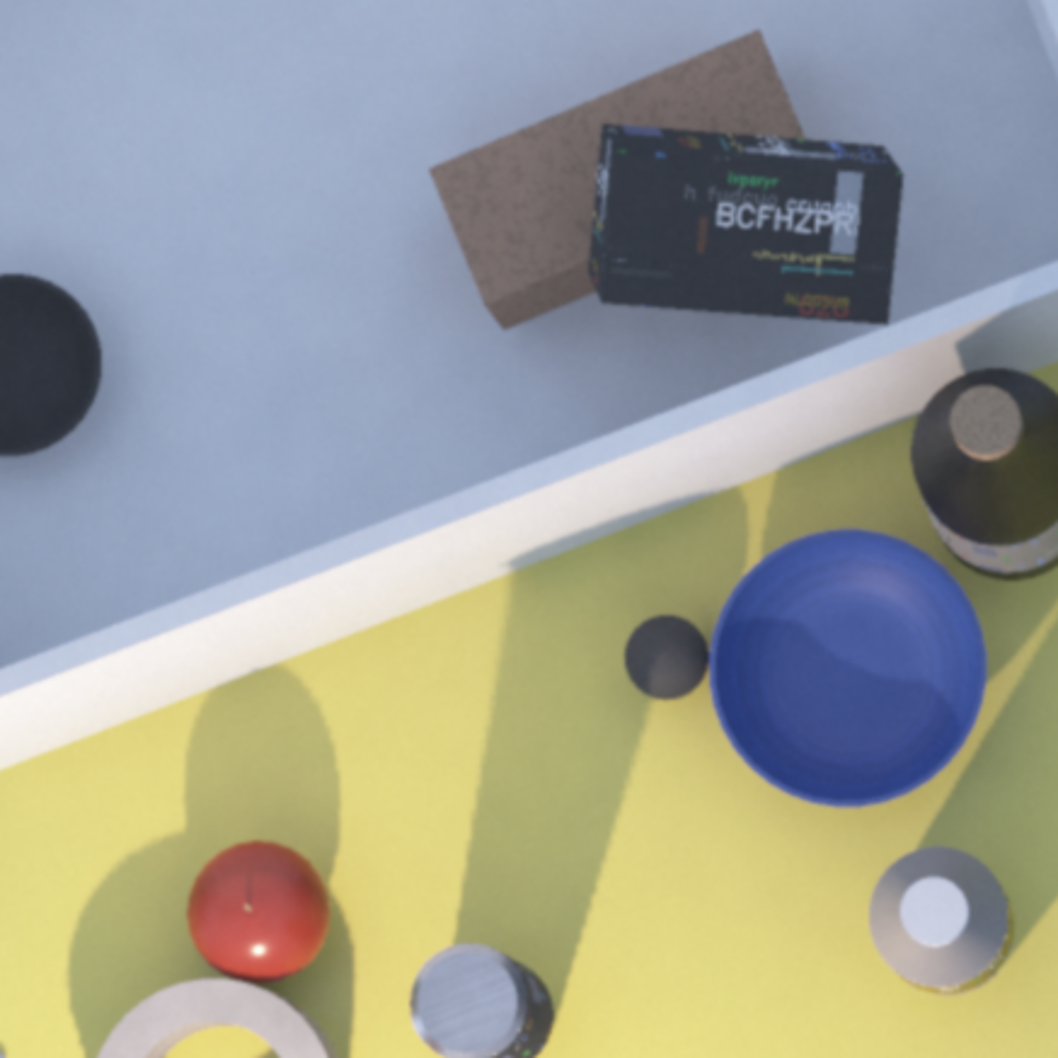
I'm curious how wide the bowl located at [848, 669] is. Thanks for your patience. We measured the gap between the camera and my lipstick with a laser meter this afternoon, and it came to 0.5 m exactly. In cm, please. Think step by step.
Distance: about 352.5 cm
Opposite edges: (710, 668), (986, 668)
Size in the image = 986 - 710 = 276 px
Focal length: about 7590 px
Real size = distance * size in the image / focal length = 352.5 * 276 / 7590 = 12.8 cm
